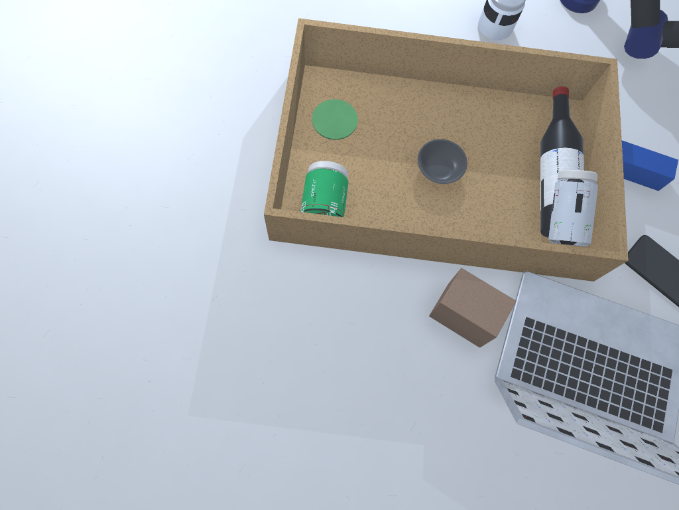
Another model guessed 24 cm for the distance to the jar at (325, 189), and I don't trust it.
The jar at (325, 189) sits 99 cm from the camera.
